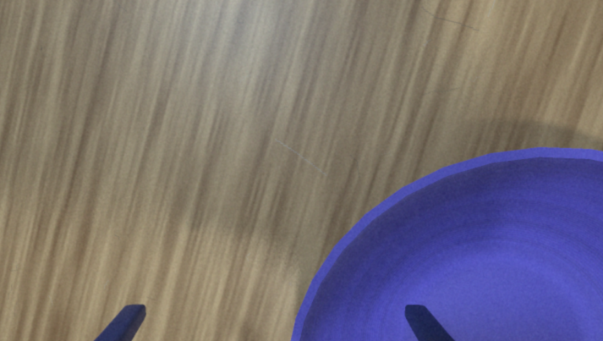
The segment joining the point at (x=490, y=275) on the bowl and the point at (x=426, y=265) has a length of 25mm.
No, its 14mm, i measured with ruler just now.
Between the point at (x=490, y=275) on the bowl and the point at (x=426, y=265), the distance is 14mm.
